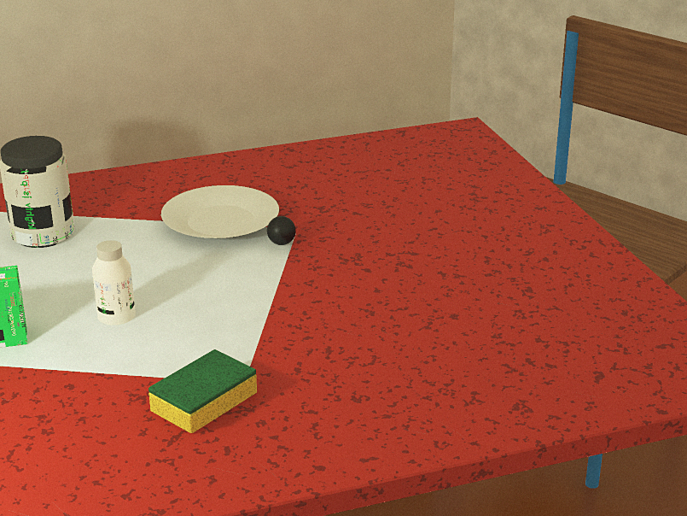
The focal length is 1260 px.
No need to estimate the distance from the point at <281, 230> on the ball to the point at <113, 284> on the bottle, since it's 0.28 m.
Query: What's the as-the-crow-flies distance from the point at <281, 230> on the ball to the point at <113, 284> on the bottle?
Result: 0.28 m
